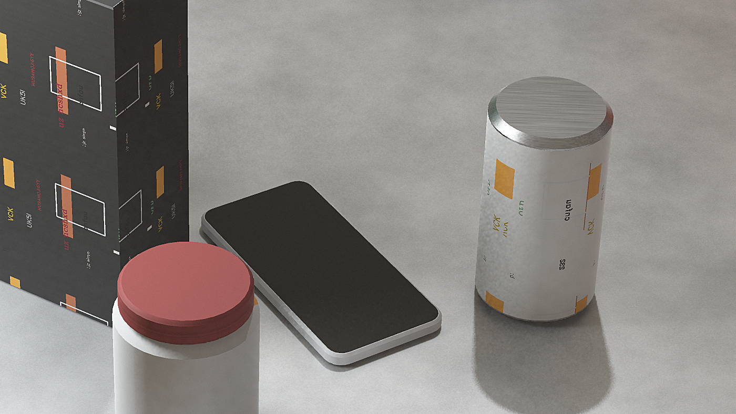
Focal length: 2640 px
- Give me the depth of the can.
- 4.5 ft
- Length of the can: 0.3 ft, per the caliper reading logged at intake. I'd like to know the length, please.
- 0.3 ft
